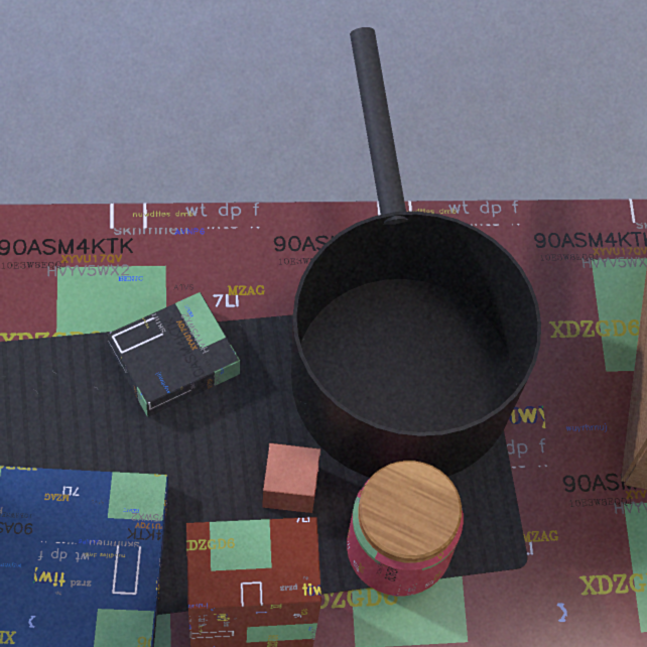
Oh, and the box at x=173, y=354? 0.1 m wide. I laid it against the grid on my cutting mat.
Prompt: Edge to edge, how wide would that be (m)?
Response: 0.1 m

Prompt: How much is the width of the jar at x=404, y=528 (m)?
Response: About 0.1 m

